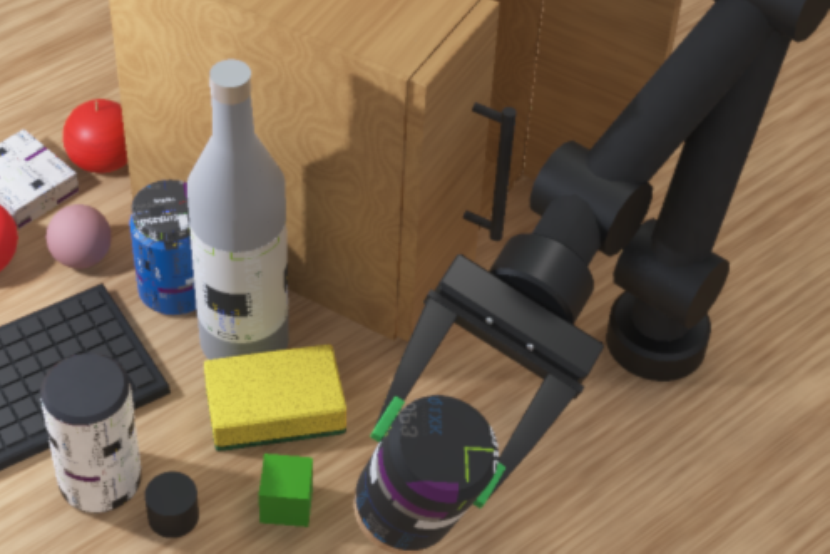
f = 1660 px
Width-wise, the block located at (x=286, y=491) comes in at 4 cm.
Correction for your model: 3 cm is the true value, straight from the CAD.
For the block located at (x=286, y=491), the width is 3 cm.
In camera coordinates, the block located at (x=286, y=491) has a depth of 96 cm.
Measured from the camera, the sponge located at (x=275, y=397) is 101 cm away.
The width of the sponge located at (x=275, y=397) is 6 cm.
